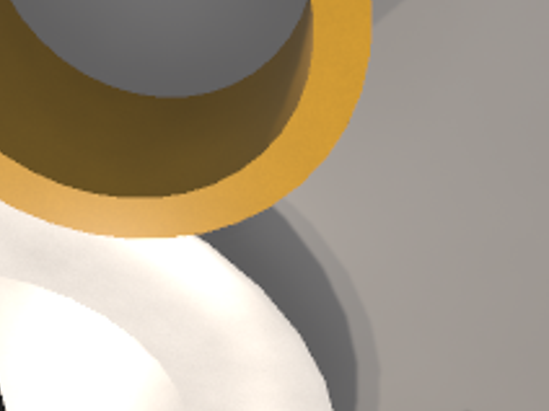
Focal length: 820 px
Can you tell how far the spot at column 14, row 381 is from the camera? 0.279 m.
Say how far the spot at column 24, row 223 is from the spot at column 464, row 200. 0.124 m.
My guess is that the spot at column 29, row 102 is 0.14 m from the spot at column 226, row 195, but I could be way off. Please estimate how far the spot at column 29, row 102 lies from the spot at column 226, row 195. 0.052 m.
